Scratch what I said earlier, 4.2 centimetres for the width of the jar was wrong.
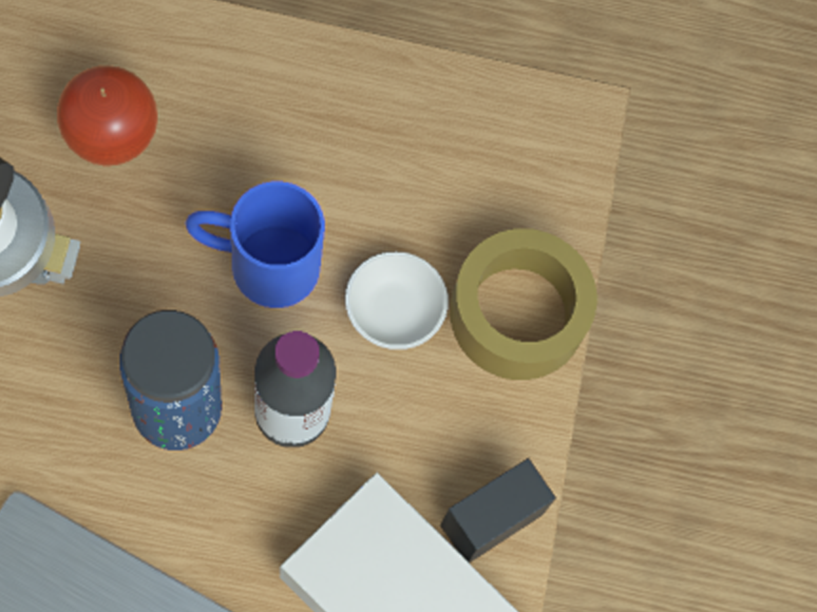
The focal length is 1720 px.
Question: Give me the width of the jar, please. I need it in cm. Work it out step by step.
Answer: Depth ≈ 117.6 cm
Edges: (125, 383), (219, 377)
Span in the image = √((219 - 125)² + (383 - 377)²) = 94 px
Real span = depth · span in the image / focal length = 117.6 · 94 / 1720 = 6.4 cm
